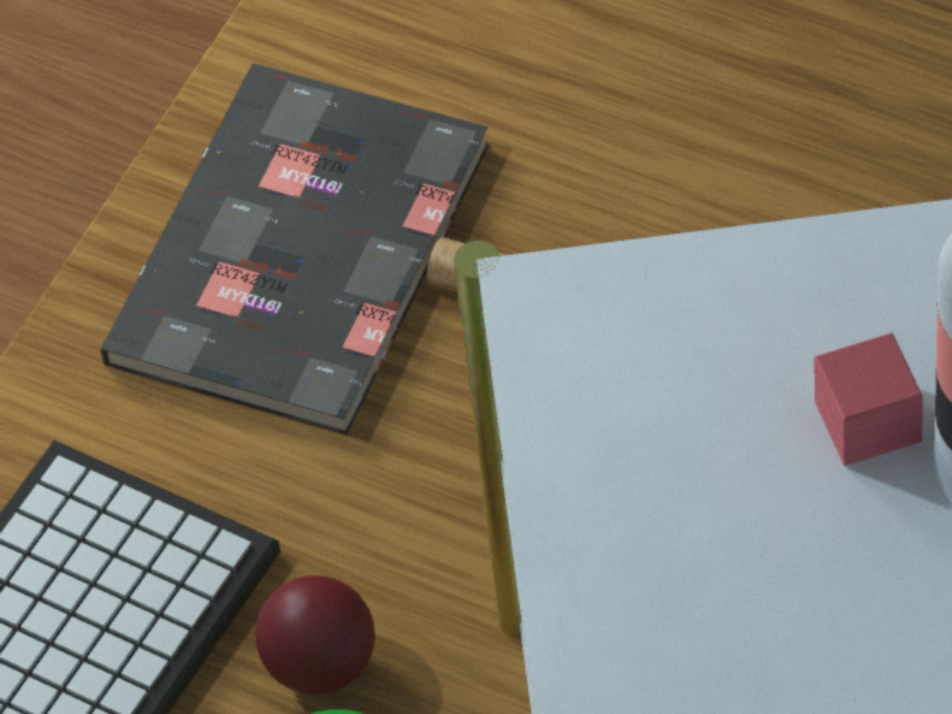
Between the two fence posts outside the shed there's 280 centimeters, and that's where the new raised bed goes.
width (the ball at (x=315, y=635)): 6 centimeters.
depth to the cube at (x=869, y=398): 189 centimeters.
